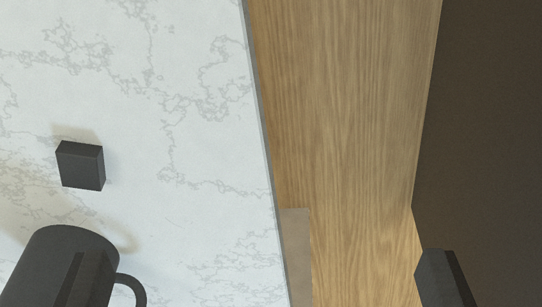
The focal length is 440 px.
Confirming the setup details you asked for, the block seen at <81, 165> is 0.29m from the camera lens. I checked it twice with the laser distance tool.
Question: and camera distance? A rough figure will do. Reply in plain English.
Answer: It's 0.29m away.

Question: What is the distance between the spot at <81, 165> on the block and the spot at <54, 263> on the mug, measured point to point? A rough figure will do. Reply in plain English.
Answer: It comes to 0.09m.

